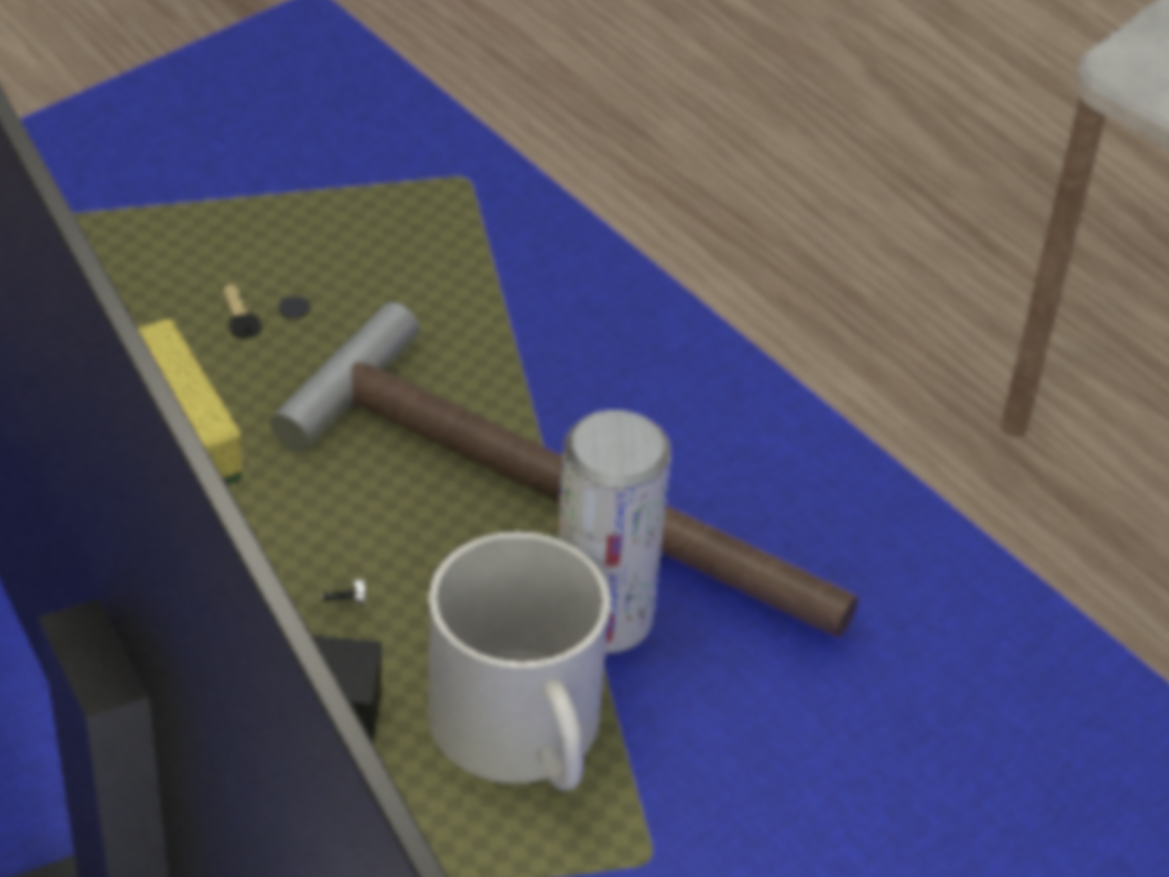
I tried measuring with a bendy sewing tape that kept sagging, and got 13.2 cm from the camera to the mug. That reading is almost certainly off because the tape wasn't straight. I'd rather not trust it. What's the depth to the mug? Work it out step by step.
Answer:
Actual size ≈ 12.4 cm
Endpoints: (503, 779), (525, 533)
Size in pixels = √((525 - 503)² + (779 - 533)²) = 247 px
Focal length ≈ 2670 px
Depth = focal length × actual size / size in pixels = 2670 × 12.4 / 247 = 134.0 cm
